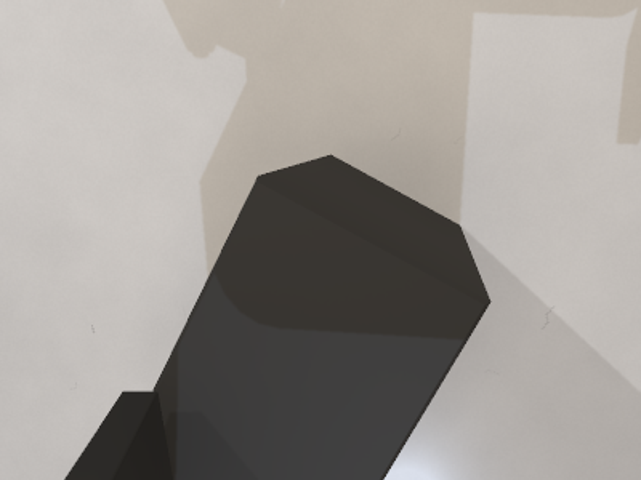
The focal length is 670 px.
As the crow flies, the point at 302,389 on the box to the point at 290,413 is 0.2 inches.
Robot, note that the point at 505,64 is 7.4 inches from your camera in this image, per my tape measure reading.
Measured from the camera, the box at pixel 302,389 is 4.5 inches away.
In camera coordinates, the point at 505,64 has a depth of 7.4 inches.
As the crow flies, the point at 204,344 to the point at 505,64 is 4.8 inches.
